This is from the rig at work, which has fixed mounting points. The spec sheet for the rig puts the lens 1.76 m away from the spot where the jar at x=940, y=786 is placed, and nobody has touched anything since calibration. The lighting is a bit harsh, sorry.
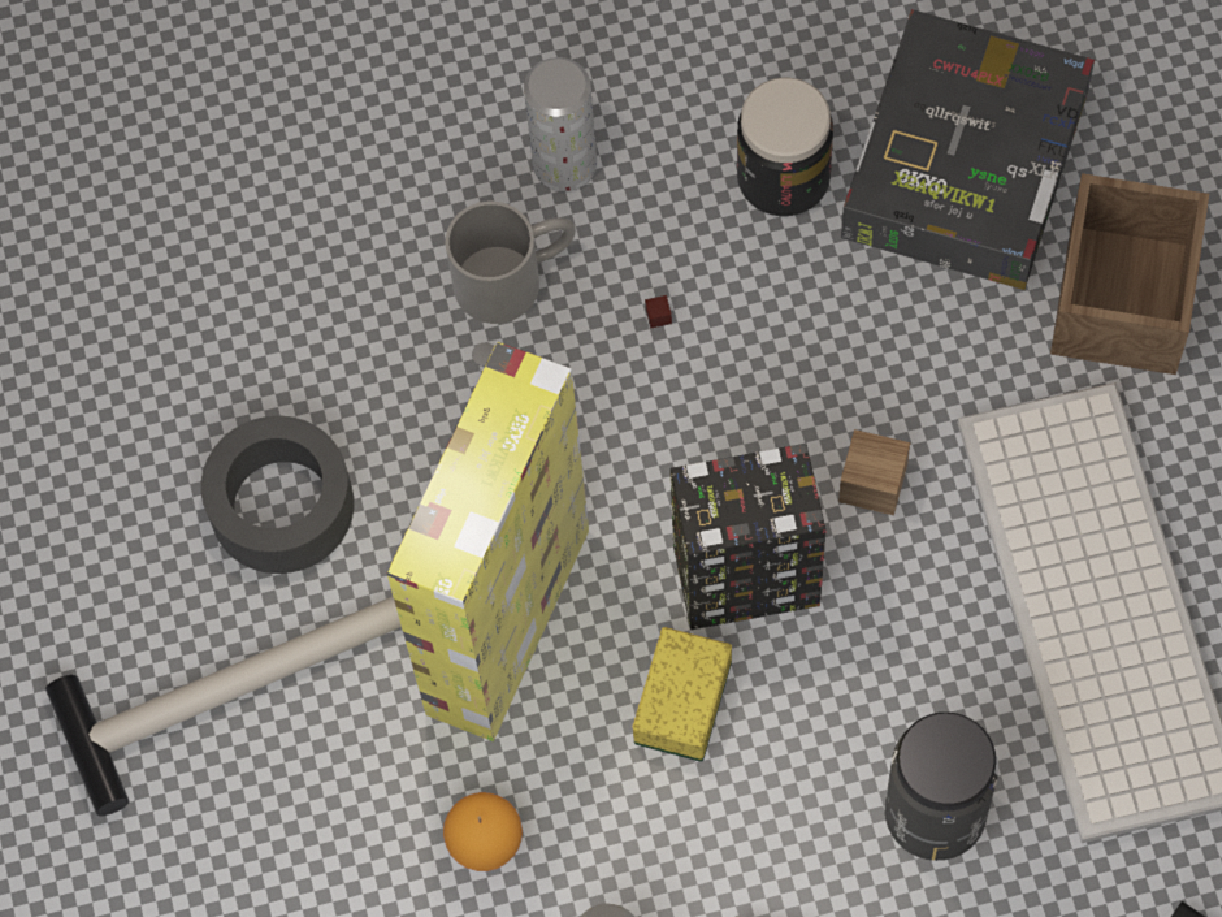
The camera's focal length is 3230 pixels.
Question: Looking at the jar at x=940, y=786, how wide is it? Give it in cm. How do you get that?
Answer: Depth ≈ 176.0 cm (from the question)
Endpoints: (890, 777), (992, 794)
Span in pixels = √((992 - 890)² + (794 - 777)²) = 103 px
Actual span = depth · span in pixels / focal length = 176.0 · 103 / 3230 = 5.6 cm
